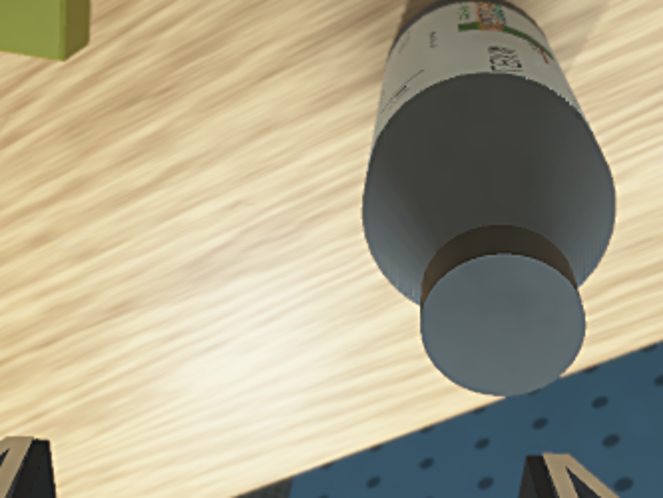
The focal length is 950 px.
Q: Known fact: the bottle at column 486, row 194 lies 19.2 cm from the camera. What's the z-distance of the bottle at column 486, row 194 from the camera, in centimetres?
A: 19.2
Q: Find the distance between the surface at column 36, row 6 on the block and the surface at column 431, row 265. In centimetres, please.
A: 19
